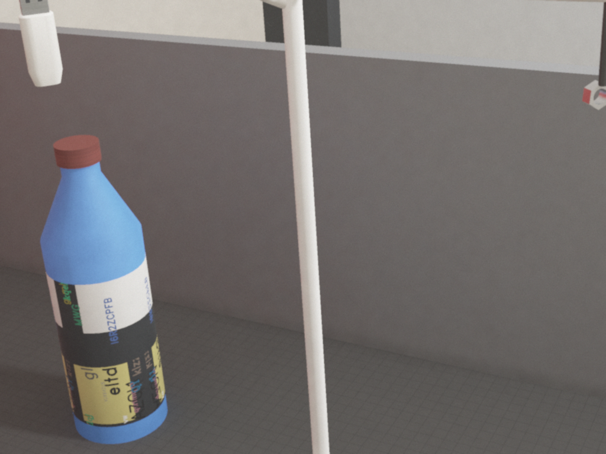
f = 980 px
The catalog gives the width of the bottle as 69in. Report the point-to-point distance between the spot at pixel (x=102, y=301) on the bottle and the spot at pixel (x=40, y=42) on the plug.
10in
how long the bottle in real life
9in
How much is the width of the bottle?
Roughly 3in. The 69in figure must have the wrong number or unit.
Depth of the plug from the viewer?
17in
